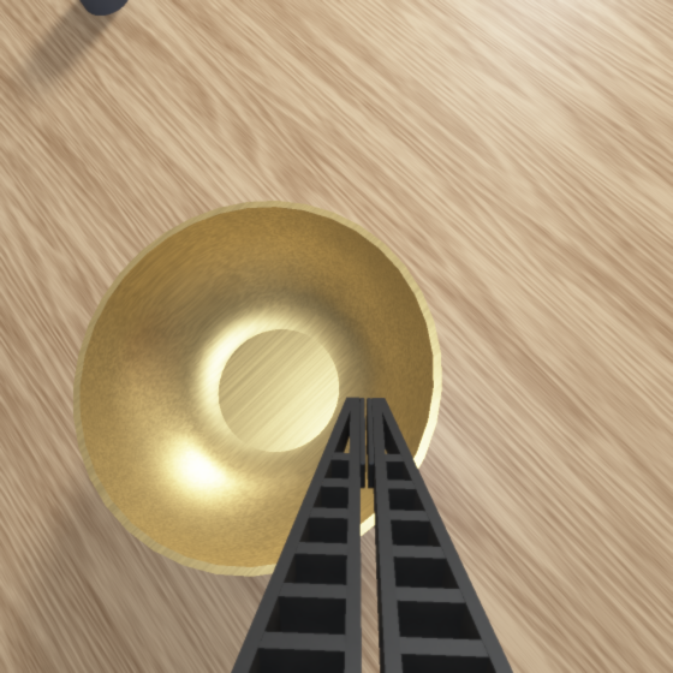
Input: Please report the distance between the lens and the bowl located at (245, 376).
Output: 246 mm.
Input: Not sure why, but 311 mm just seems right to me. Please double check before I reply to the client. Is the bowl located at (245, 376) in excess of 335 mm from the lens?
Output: no
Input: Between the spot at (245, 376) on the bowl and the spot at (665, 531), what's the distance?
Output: Around 195 mm, point to point.
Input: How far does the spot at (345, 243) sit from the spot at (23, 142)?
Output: Roughly 229 mm in a straight line.
